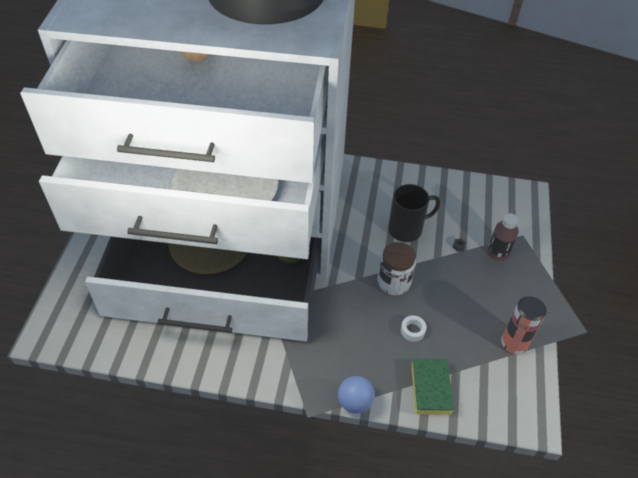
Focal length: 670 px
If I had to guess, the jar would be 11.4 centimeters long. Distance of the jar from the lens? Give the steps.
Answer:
Physical size ≈ 11.2 cm
Opposite edges: (391, 294), (401, 242)
Apparent size = √((401 - 391)² + (294 - 242)²) = 53 px
Distance = focal length · physical size / apparent size = 670 · 11.2 / 53 = 141.6 cm
